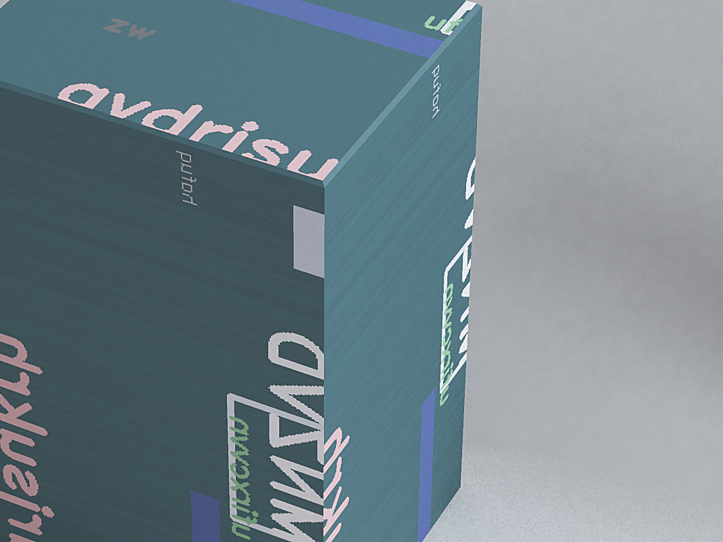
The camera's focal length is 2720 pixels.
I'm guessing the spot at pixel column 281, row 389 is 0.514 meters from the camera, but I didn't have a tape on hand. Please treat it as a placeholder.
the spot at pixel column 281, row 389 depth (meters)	0.5
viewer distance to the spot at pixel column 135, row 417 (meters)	0.524
